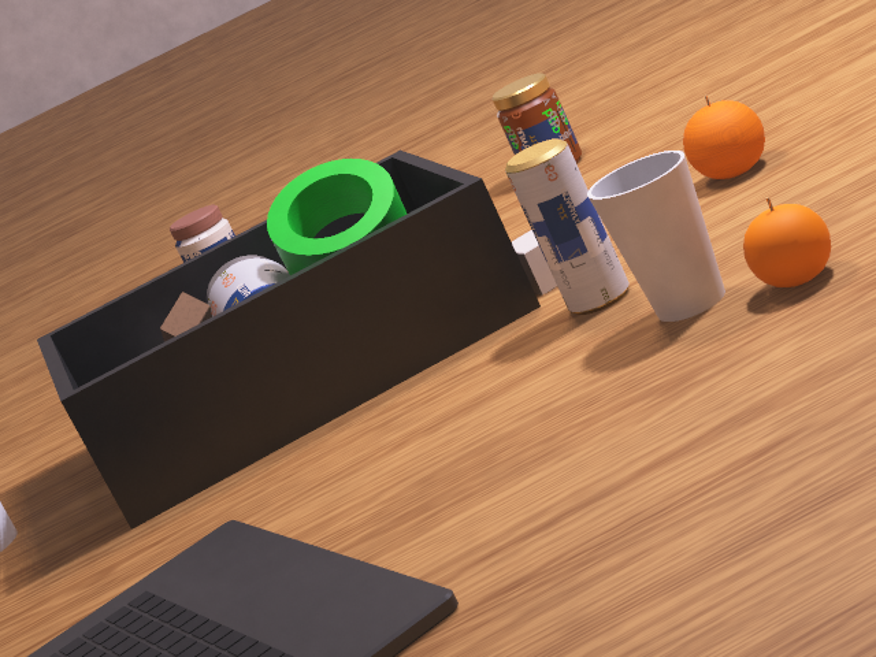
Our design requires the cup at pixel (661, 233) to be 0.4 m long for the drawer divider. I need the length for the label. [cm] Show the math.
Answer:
Depth ≈ 138.5 cm
Edge pixels: (630, 163), (703, 309)
Size in the image = √((703 - 630)² + (309 - 163)²) = 163 px
Focal length ≈ 1860 px
Actual size = depth · size in the image / focal length = 138.5 · 163 / 1860 = 12.1 cm
